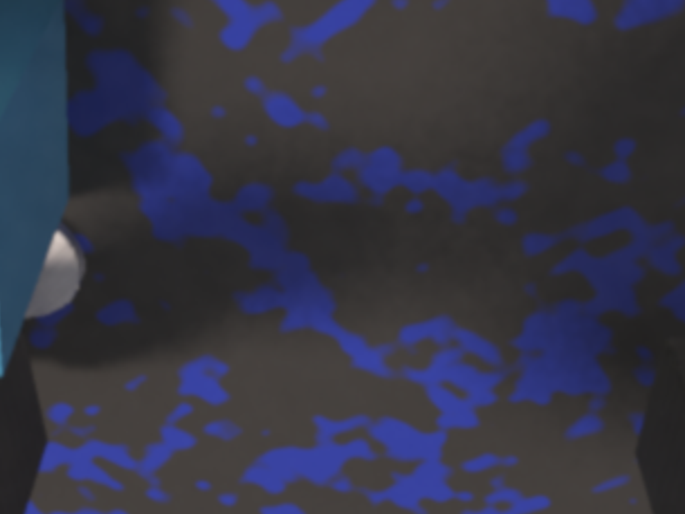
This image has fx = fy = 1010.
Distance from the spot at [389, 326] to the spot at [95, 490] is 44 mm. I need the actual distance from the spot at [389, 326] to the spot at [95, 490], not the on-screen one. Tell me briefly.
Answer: Based on your figure, 44 mm.
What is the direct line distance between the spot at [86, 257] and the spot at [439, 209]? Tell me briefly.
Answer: I get 34 mm.
